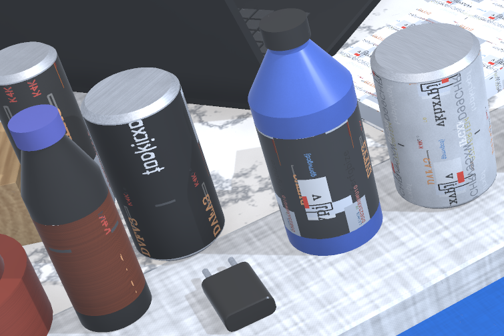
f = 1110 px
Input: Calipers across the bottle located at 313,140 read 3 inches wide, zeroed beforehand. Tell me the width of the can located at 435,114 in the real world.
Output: 3 inches
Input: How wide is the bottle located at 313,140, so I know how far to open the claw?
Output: 3 inches
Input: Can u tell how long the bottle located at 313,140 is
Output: It's 8 inches long.
